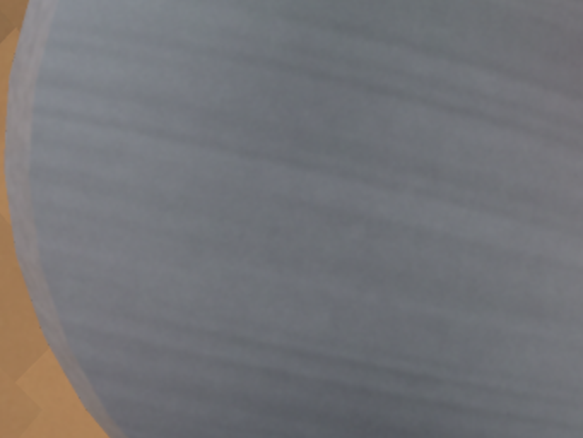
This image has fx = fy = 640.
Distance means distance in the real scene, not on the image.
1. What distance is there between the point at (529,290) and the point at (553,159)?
approx. 9 mm
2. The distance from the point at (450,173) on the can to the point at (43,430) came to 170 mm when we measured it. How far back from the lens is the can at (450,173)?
approx. 38 mm
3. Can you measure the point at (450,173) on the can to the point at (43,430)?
170 mm
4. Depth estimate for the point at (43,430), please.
approx. 172 mm
